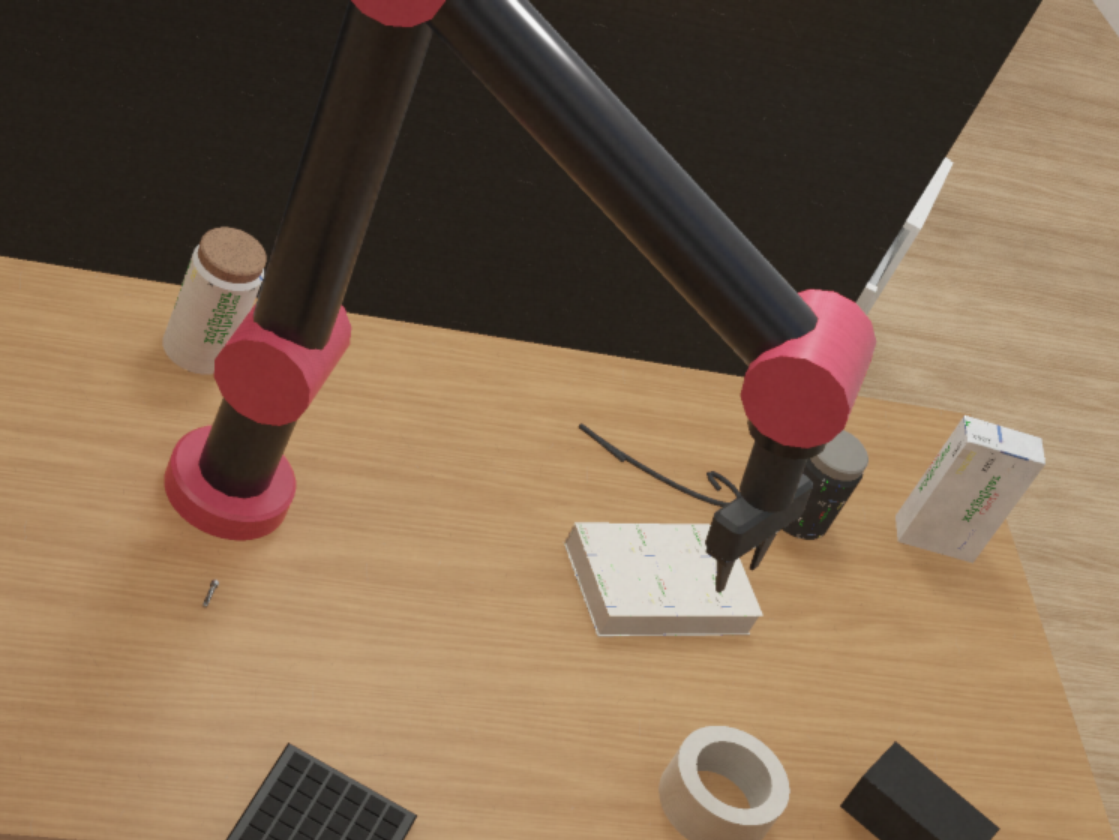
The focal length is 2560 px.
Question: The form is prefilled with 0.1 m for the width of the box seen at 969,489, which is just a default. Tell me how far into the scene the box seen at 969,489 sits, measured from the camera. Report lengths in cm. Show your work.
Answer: Actual span: about 9.9 cm
Edges: (932, 464), (1006, 515)
Apparent span = sqrt((1006 - 932)^2 + (515 - 464)^2) = 90 px
Depth = focal length * actual span / apparent span = 2560 * 9.9 / 90 = 281.6 cm
